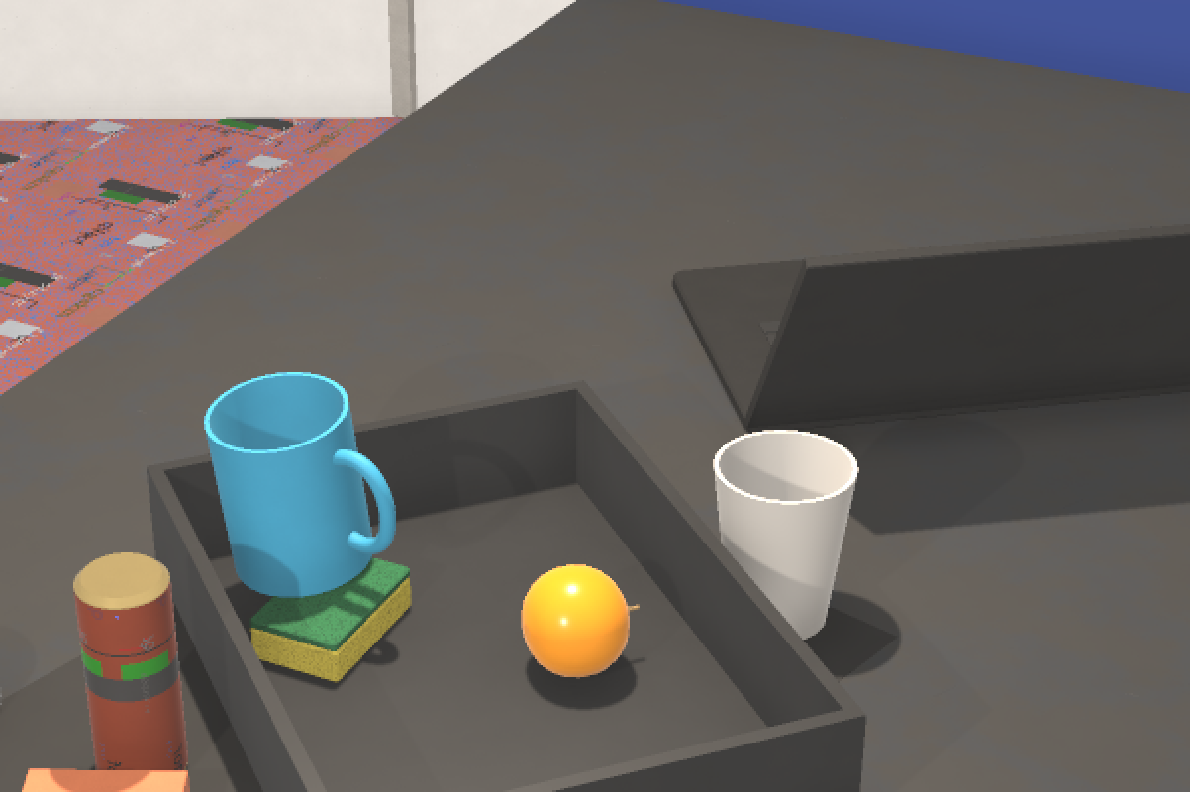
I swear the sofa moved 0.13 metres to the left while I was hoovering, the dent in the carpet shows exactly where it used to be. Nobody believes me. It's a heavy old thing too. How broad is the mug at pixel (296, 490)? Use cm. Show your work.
Distance from the camera ≈ 147.2 cm
Opposite edges: (220, 500), (375, 466)
Size in the image = √((375 − 220)² + (500 − 466)²) = 159 px
Focal length ≈ 2470 px
Actual size = distance from the camera × size in the image / focal length = 147.2 × 159 / 2470 = 9.5 cm
